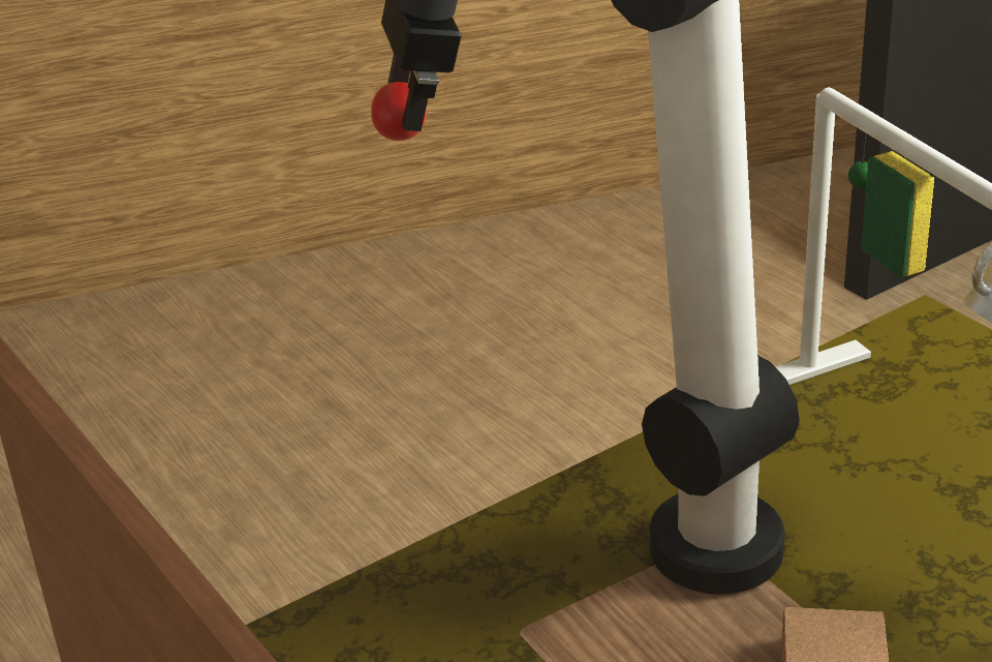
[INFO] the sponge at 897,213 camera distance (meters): 1.61
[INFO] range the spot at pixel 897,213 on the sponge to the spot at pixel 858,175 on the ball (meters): 0.09
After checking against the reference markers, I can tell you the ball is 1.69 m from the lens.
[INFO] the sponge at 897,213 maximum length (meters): 0.12
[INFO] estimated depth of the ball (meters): 1.69
